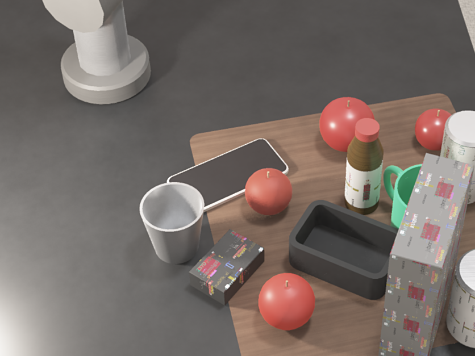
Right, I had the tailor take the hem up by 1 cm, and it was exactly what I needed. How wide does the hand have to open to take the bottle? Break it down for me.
Depth ≈ 136.1 cm
Endpoints: (347, 165), (382, 167)
Span in pixels = sqrt((382 - 347)^2 + (167 - 165)^2) = 35 px
Focal length ≈ 1060 px
True span = depth * span in pixels / focal length = 136.1 * 35 / 1060 = 4.5 cm
